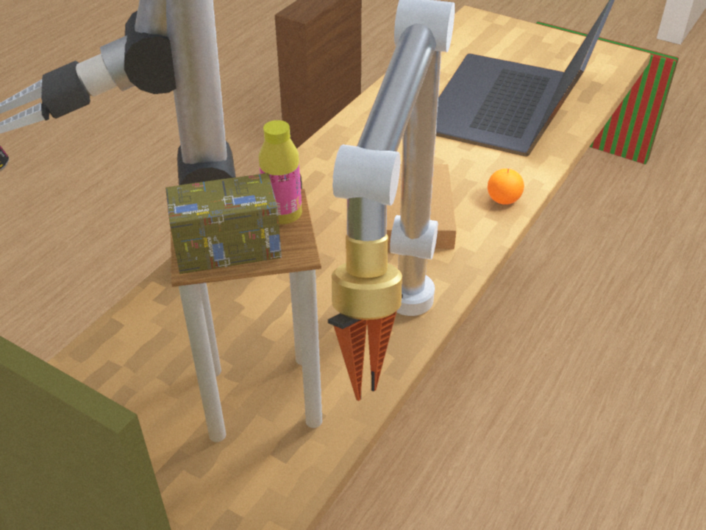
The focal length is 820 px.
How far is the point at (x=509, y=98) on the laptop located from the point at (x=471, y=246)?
49.6 cm
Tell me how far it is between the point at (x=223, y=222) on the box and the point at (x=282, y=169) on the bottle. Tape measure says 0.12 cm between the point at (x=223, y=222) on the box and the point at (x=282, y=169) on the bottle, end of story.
Roughly 10 cm. The 0.12 cm figure must have the wrong number or unit.
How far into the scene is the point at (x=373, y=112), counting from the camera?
92.8 cm
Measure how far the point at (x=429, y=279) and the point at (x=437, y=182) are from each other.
25.3 cm
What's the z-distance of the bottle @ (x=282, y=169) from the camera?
95.6 cm
